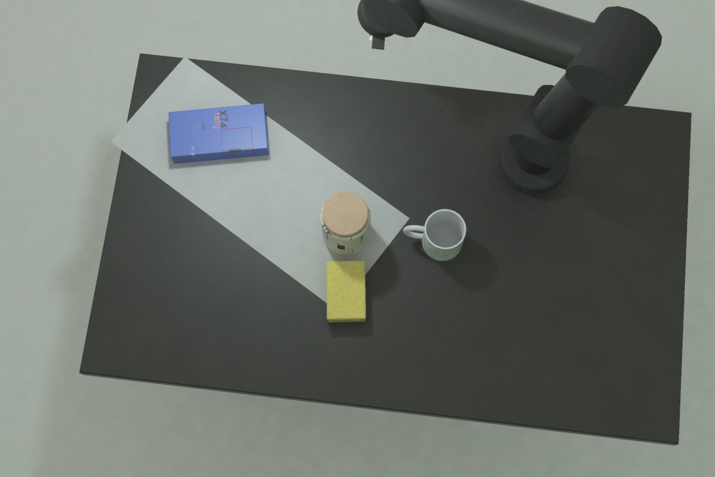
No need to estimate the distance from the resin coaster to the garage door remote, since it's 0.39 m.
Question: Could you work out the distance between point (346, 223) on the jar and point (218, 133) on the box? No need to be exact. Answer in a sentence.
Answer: That's roughly 0.3 m.

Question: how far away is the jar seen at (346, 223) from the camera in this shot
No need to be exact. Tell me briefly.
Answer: Close to 1.9 m.

